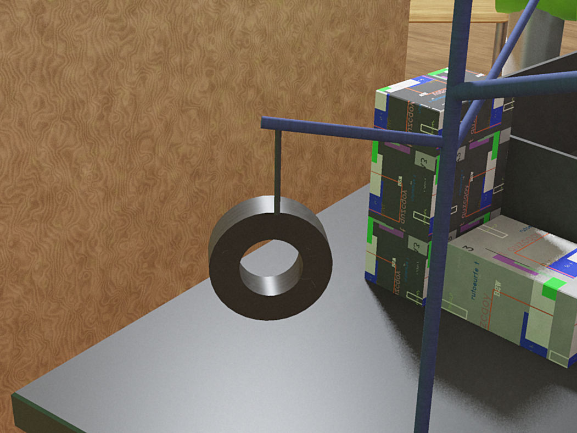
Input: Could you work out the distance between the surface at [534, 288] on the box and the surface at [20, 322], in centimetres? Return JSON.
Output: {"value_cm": 53.3}
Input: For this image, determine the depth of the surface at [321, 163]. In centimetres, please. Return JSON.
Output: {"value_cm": 136.6}
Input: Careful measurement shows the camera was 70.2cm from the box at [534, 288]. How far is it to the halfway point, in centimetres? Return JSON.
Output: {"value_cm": 35.1}
